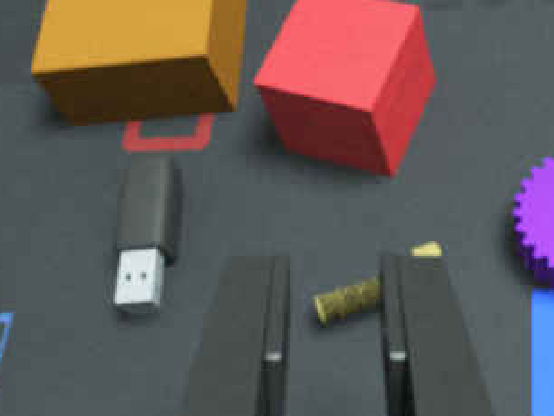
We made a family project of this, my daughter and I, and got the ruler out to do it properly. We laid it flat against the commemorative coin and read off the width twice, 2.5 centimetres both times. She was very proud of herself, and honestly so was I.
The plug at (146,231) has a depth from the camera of 22 centimetres.
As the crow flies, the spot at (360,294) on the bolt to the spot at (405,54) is 5 centimetres.
